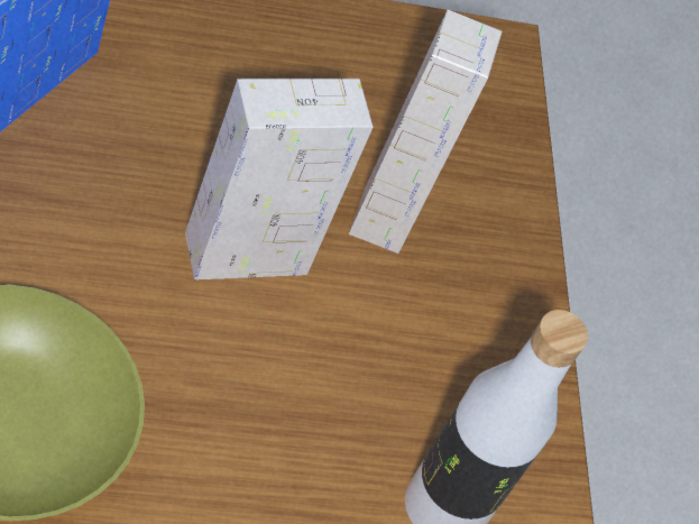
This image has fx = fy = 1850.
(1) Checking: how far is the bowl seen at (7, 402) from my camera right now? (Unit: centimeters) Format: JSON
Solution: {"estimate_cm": 122.8}
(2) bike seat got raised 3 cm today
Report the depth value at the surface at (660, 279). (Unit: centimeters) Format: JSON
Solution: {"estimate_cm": 241.3}
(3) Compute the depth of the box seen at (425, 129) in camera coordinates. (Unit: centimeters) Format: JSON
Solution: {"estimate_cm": 127.2}
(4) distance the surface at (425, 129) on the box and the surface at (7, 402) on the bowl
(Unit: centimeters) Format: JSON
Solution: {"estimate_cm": 33.5}
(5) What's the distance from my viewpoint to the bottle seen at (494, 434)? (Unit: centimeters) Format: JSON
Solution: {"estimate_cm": 114.6}
